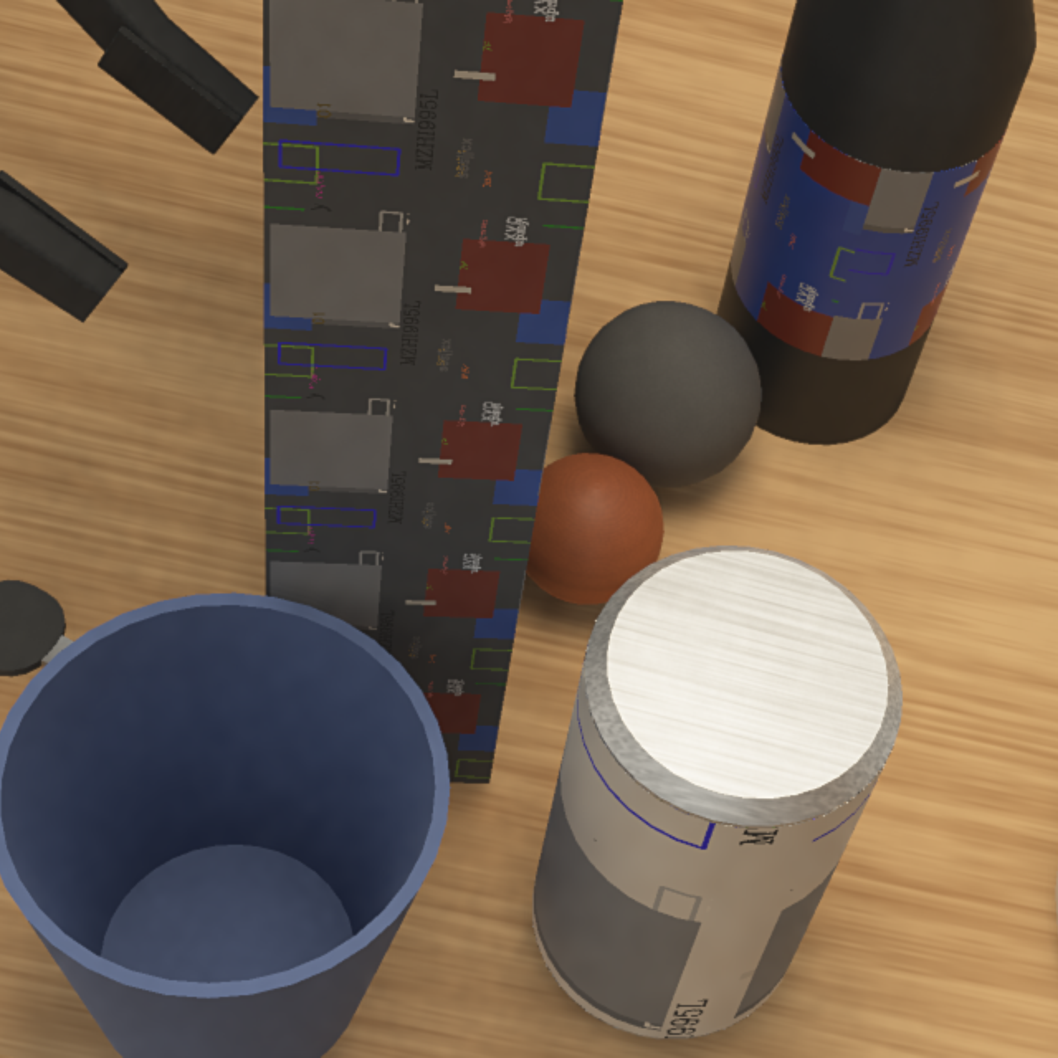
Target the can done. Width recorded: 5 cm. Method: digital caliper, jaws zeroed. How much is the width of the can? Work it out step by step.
Real span ≈ 5.0 cm (from the question)
No estimate is needed, so the answer is 5.0 cm.
